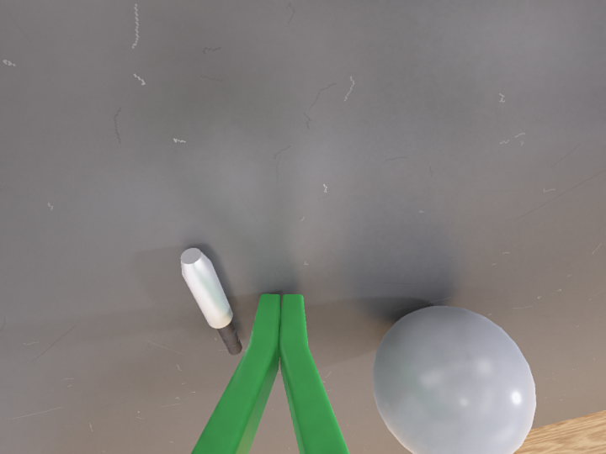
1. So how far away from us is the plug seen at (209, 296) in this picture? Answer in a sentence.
In camera coordinates, the plug seen at (209, 296) has a depth of 13.1 centimetres.
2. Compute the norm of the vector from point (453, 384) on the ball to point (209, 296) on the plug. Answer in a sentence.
A string stretched from point (453, 384) on the ball to point (209, 296) on the plug would measure 9.4 centimetres.
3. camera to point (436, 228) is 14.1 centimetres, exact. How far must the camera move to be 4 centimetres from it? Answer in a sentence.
That comes to 10.1 centimetres.
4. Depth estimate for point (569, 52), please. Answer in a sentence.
The range from the camera to point (569, 52) is 9.7 centimetres.
